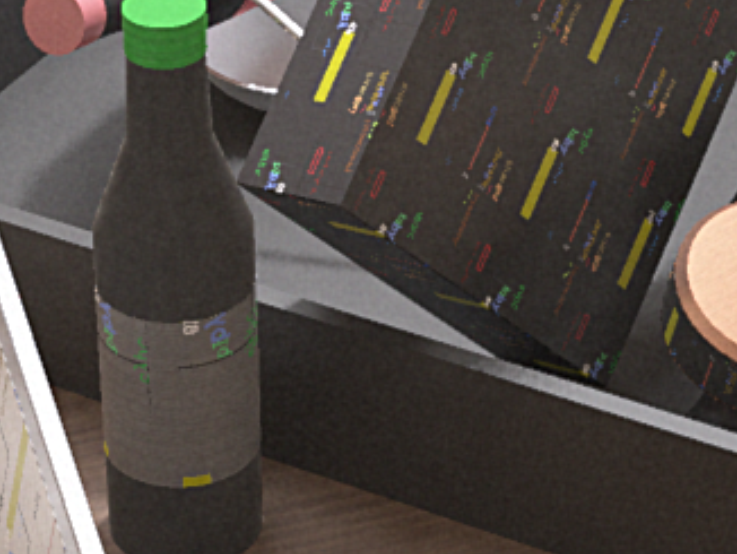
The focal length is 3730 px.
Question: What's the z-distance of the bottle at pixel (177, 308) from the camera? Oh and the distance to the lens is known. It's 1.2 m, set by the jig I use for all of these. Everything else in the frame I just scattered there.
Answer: 1.2 m

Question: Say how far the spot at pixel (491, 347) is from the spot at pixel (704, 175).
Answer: 0.16 m

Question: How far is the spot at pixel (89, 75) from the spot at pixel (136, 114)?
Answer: 0.35 m

